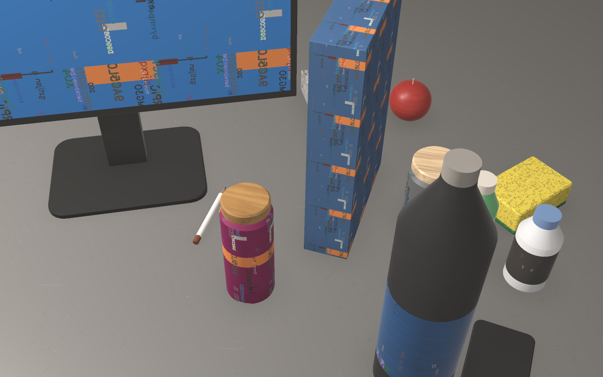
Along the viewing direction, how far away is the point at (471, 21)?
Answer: around 1.318 meters
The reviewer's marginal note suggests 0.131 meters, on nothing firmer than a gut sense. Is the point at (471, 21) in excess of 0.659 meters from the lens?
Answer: yes
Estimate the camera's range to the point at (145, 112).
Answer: around 1.078 meters
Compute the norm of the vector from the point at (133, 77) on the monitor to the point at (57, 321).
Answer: around 0.323 meters
